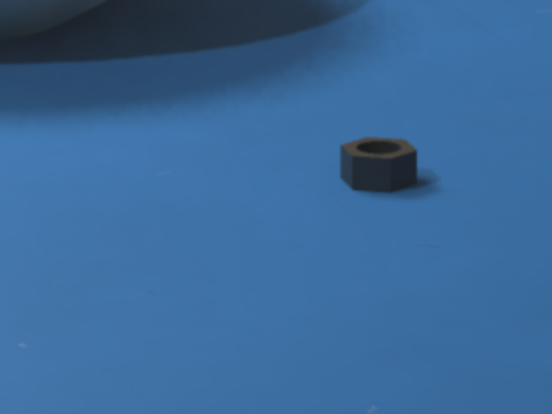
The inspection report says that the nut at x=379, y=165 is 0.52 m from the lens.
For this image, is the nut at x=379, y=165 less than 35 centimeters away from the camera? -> No.
